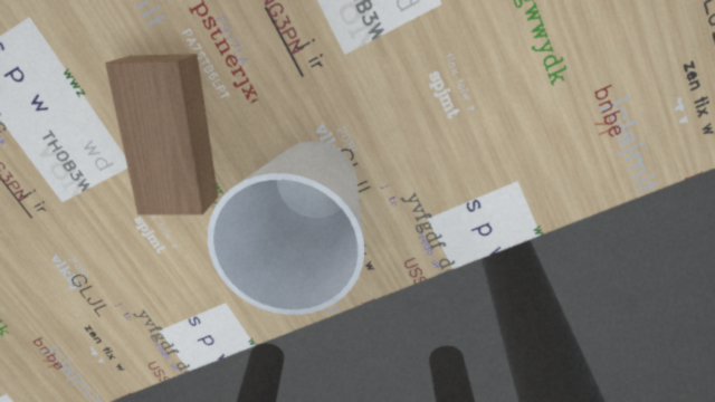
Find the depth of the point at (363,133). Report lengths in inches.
13.1
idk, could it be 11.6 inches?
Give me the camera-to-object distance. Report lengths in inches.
13.1
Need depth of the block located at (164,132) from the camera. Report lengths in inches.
12.2
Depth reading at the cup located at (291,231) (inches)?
13.2
